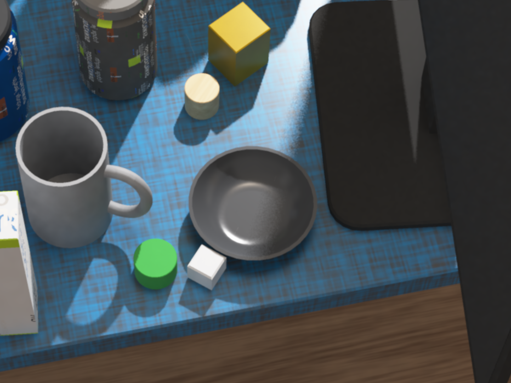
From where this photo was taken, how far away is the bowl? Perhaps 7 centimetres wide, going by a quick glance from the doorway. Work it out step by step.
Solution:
Actual span ≈ 10.3 cm
Endpoints: (188, 203), (317, 203)
Span in the image = 317 - 188 = 129 px
Focal length ≈ 1680 px
Depth = focal length × actual span / span in the image = 1680 × 10.3 / 129 = 134.1 cm
